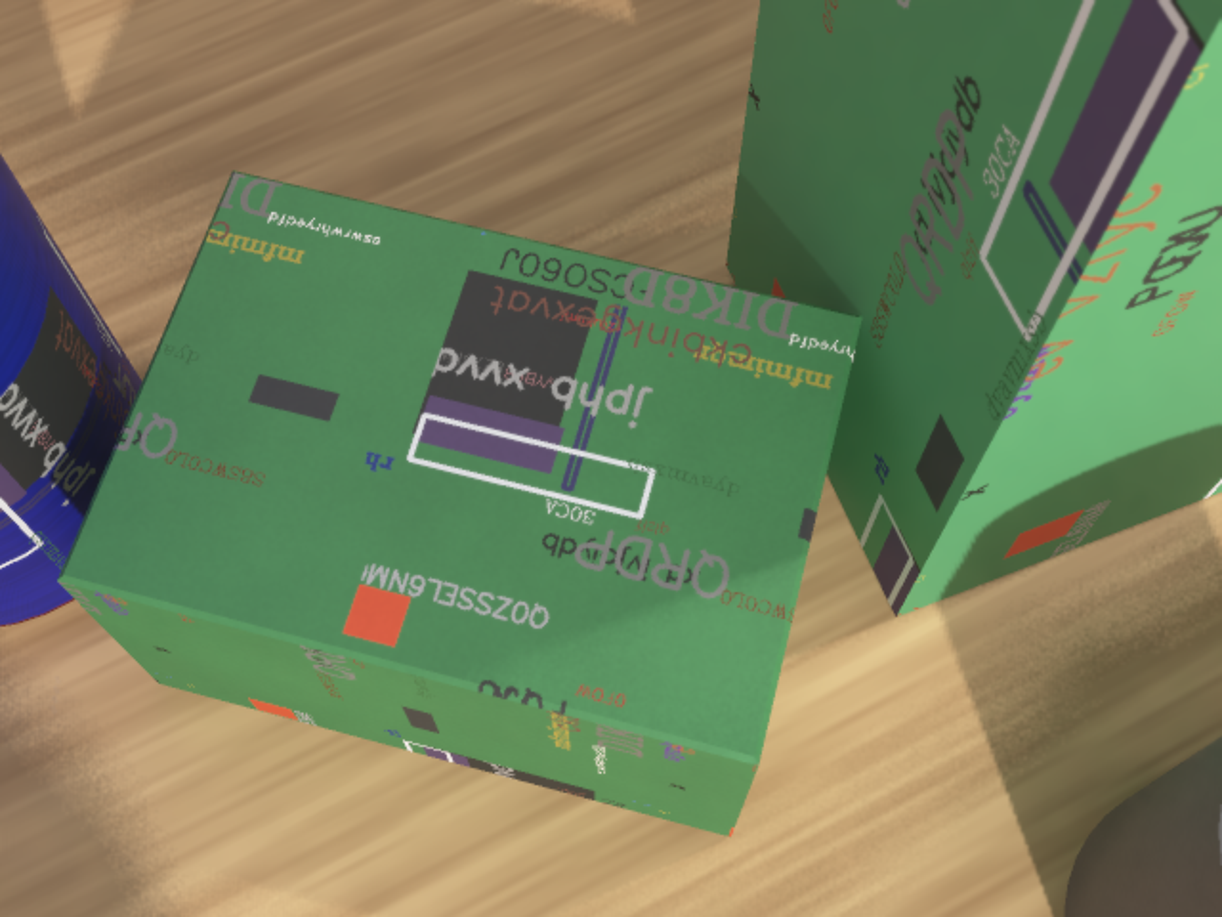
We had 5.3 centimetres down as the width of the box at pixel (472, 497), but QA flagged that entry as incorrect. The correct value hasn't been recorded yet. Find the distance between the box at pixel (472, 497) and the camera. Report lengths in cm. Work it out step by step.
True span ≈ 9.0 cm
Edge pixels: (126, 421), (801, 577)
Span in pixels = √((801 − 126)² + (577 − 421)²) = 693 px
Focal length ≈ 1580 px
Depth = focal length × true span / span in pixels = 1580 × 9.0 / 693 = 20.5 cm
